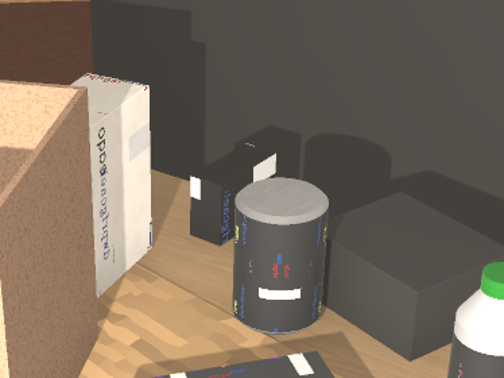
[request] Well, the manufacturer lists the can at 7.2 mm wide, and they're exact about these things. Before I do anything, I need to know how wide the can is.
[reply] It looks closer to 7.2 centimeters, so I'd double-check that 7.2 mm.
